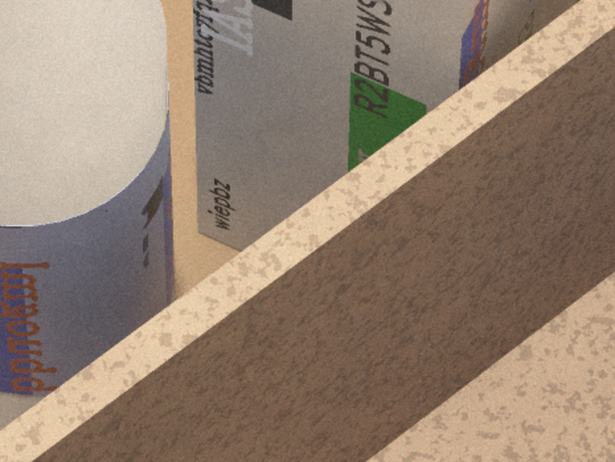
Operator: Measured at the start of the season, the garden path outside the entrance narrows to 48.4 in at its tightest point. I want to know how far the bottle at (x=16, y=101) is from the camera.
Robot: 40.9 in.
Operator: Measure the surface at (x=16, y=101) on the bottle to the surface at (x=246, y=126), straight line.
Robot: 4.6 in.
